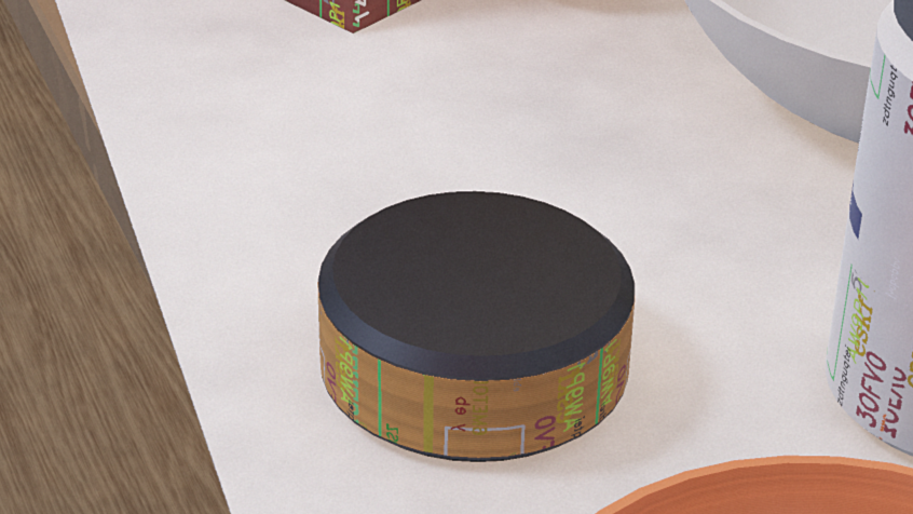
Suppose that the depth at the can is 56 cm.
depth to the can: 56 cm
